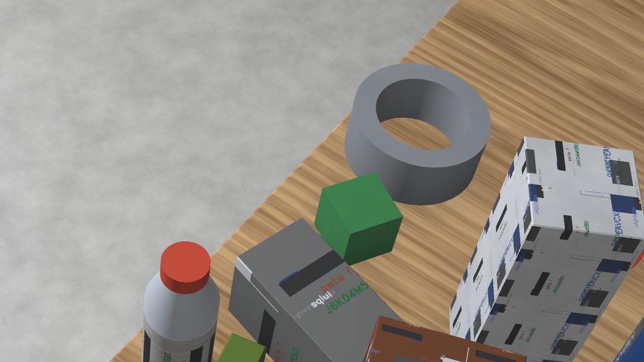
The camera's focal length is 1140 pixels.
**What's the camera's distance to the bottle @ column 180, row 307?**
Approximately 69.6cm.

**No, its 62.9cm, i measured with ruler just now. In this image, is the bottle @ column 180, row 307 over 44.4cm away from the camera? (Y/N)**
Y.

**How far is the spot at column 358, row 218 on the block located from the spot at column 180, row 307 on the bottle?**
Approximately 16.9cm.

